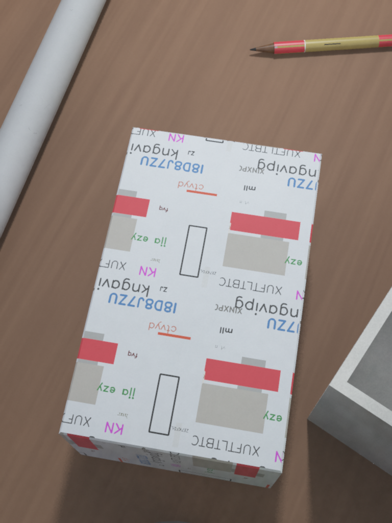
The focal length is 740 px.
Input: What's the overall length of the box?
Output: 16.5 centimetres
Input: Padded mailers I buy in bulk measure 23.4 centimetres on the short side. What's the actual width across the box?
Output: 9.6 centimetres
